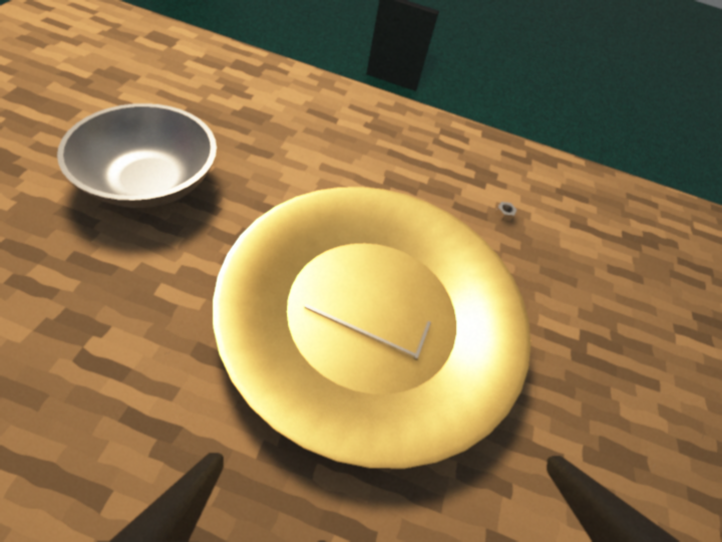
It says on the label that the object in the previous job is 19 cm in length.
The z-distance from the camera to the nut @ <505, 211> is 33 cm.
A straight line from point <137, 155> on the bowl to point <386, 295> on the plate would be 20 cm long.
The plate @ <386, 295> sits 27 cm from the camera.
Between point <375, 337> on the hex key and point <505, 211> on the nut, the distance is 16 cm.
